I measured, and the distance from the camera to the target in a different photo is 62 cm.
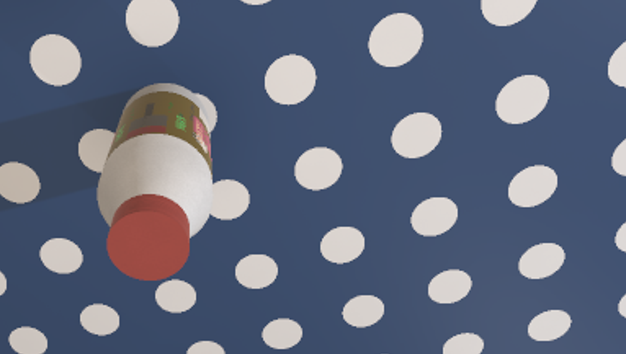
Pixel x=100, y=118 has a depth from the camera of 29.2 cm.
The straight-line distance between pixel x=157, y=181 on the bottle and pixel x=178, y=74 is 10.3 cm.
